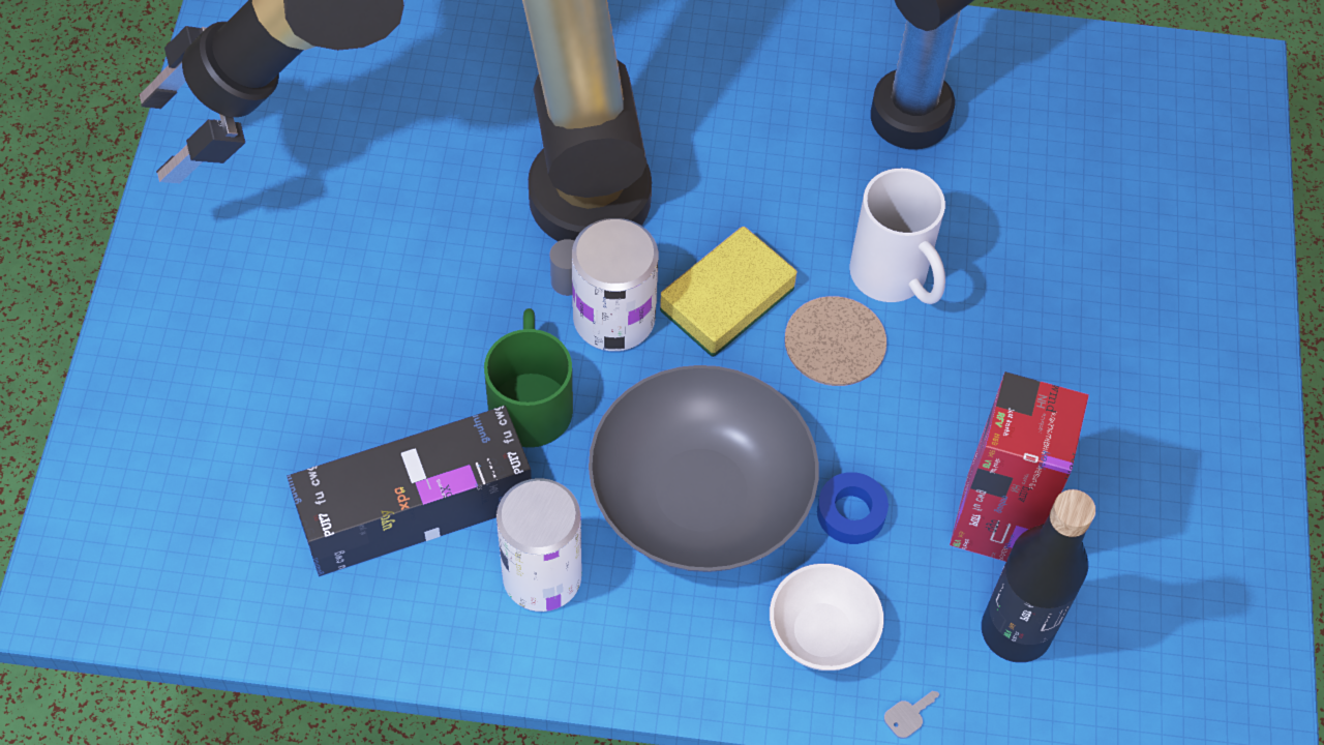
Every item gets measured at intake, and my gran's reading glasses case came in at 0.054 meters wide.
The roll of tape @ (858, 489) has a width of 0.06 meters.
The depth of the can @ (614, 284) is 1.68 meters.
